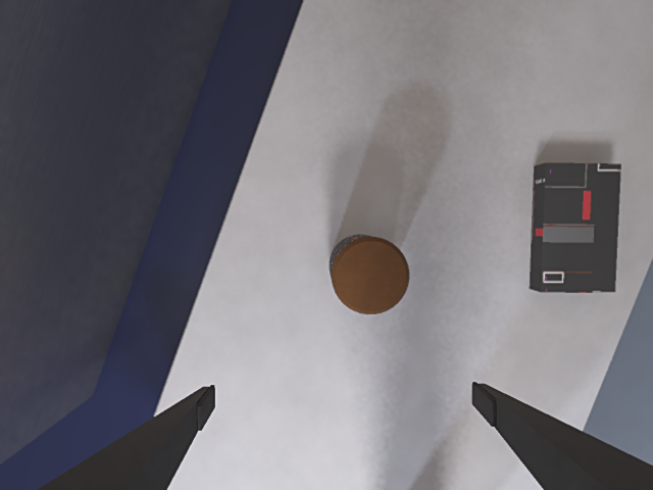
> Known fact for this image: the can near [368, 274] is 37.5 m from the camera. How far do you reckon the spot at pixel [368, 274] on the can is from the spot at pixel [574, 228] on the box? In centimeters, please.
Just about 26.3 centimetres.
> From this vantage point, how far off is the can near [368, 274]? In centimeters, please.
Roughly 37.5 centimetres. The 37.5 m figure must have the wrong number or unit.
